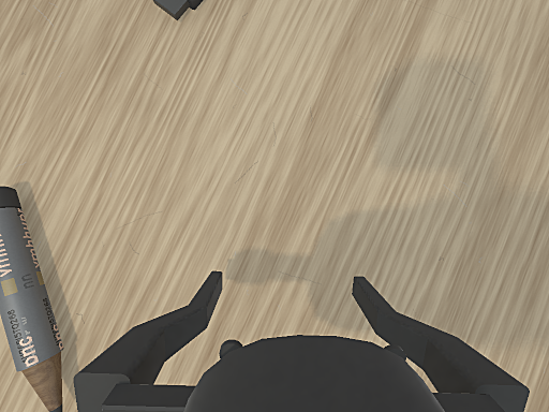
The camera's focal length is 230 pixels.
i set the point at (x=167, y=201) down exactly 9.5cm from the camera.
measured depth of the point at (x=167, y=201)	9.5cm
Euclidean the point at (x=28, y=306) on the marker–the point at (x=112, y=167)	5.7cm
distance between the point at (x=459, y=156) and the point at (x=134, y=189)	13.4cm
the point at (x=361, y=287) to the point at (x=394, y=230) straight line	3.1cm
